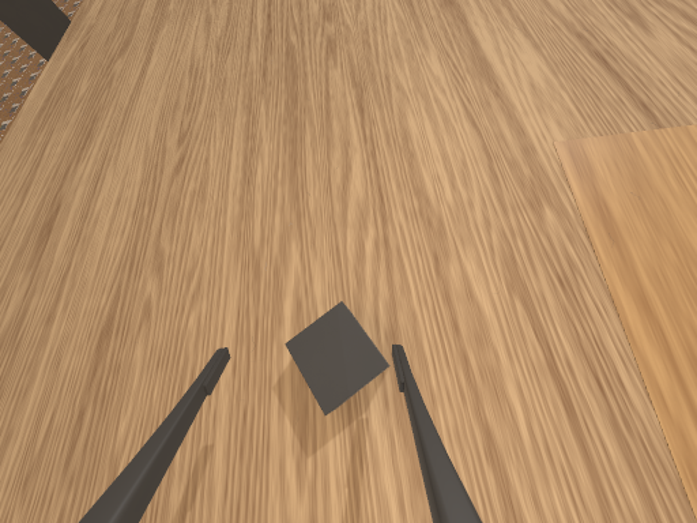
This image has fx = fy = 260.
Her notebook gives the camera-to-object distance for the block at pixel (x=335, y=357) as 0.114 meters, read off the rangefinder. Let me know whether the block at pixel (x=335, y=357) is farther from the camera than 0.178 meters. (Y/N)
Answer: N
